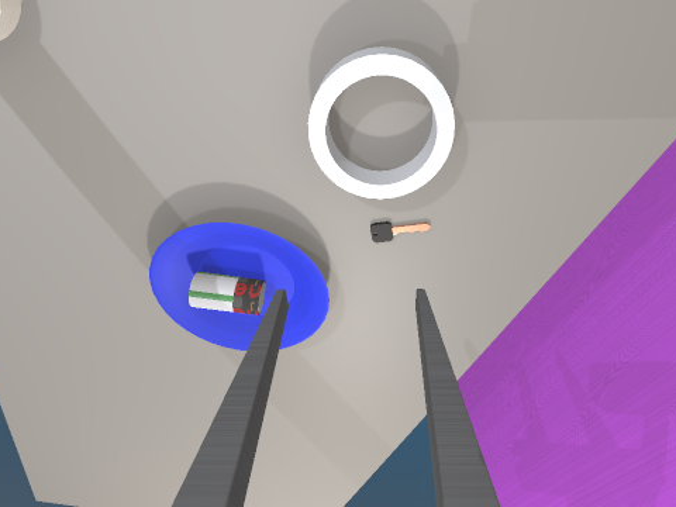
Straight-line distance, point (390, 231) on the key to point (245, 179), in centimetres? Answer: Estimated: 12.8 centimeters.
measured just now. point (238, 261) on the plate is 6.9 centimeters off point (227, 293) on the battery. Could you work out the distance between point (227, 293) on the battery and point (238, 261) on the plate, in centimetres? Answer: Straight line: 6.9 centimeters.
